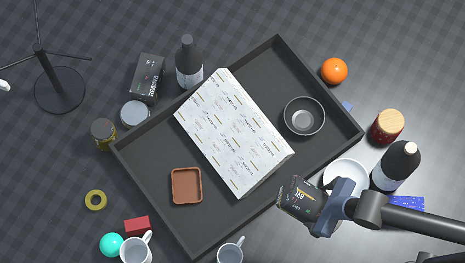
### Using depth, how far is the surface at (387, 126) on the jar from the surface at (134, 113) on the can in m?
0.72 m

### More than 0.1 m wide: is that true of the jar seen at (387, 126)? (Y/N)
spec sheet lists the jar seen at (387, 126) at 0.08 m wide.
N

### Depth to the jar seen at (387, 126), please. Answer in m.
2.15 m

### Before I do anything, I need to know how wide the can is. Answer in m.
0.09 m

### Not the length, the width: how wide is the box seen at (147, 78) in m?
0.08 m

